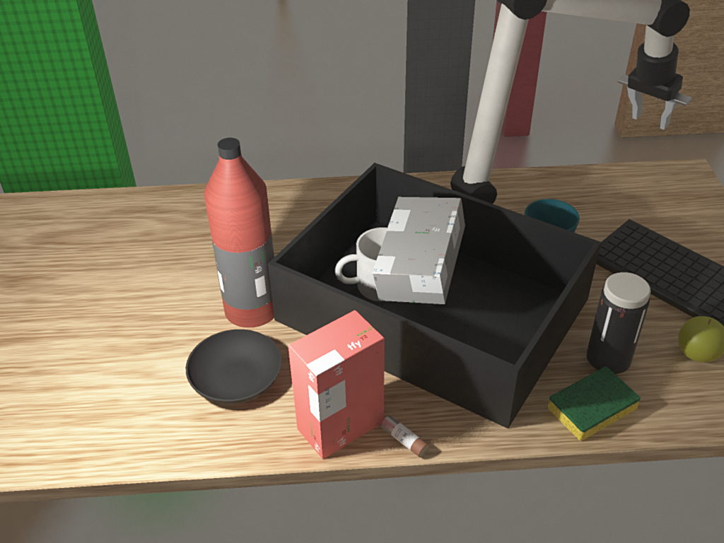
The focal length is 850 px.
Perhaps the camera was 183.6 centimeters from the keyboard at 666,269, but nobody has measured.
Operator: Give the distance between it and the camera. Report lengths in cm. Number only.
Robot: 137.6
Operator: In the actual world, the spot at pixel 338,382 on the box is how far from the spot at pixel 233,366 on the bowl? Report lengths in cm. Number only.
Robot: 25.4
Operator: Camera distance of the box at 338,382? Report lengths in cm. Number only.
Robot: 105.4
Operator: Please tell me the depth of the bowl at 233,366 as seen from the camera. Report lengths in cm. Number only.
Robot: 125.1
